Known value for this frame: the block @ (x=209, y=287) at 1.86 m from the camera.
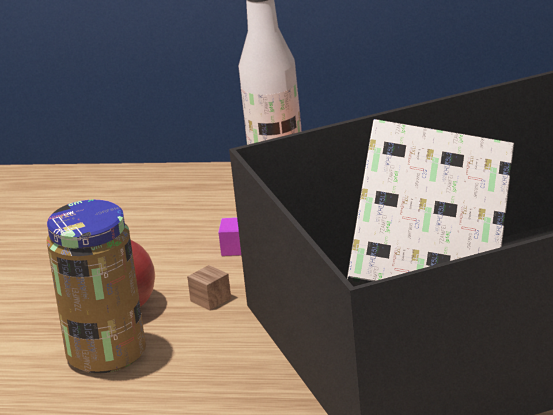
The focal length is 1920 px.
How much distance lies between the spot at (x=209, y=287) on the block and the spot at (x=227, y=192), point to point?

Around 0.25 m.

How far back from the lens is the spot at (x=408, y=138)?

Around 1.72 m.

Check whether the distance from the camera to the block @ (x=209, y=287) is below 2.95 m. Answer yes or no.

Yes.

